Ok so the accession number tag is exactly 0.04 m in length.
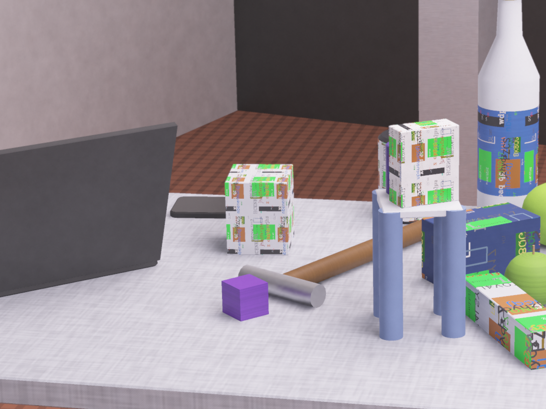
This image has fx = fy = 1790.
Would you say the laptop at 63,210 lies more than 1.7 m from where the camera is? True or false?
true
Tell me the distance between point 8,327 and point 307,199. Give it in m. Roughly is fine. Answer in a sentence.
It comes to 0.6 m.
